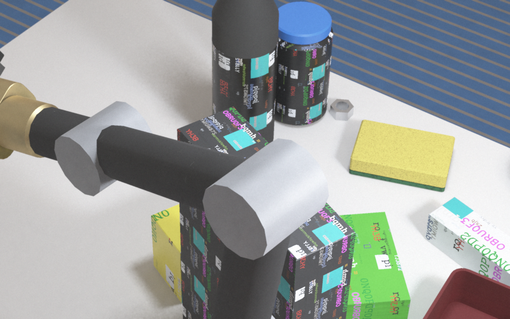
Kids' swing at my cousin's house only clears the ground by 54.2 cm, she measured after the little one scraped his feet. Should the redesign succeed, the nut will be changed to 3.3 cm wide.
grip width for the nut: 2.8 cm
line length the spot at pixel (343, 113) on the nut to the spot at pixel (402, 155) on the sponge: 11.4 cm
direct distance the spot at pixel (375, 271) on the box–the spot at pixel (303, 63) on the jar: 31 cm
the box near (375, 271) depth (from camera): 117.5 cm
